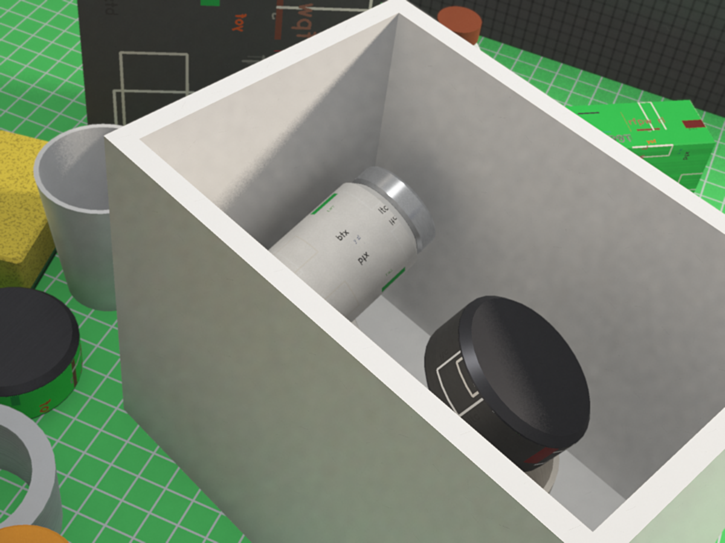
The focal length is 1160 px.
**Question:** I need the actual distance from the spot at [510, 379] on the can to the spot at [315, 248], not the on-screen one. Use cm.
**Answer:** About 14.3 cm apart.

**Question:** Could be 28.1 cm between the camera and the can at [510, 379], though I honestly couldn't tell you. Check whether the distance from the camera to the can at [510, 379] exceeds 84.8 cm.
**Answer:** No.

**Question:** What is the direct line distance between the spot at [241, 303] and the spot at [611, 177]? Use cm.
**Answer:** Just about 19.9 cm.

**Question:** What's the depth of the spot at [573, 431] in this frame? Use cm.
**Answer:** 55.5 cm, roughly.

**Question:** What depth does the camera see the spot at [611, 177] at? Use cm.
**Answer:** Depth: 58.6 cm.

